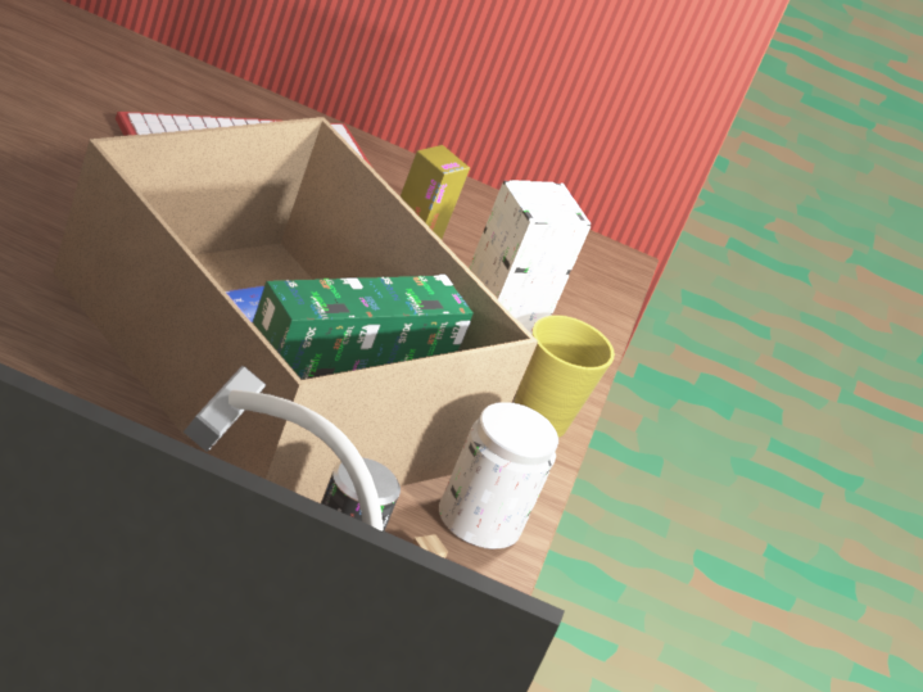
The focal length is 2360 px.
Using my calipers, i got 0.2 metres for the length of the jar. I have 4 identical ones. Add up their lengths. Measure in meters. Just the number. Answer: 0.8
